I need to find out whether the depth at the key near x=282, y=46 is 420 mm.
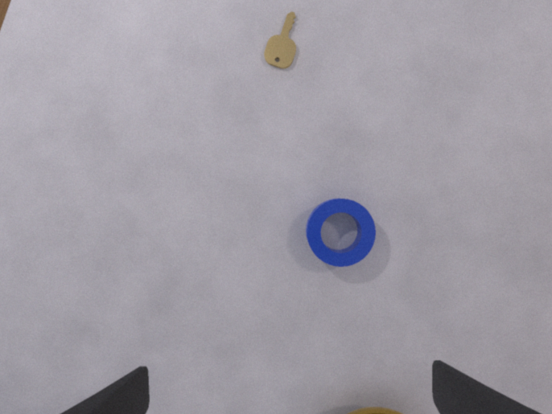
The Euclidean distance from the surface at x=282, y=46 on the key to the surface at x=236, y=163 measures 102 mm.
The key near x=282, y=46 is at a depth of 309 mm.
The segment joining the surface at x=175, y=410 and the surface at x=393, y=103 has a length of 317 mm.
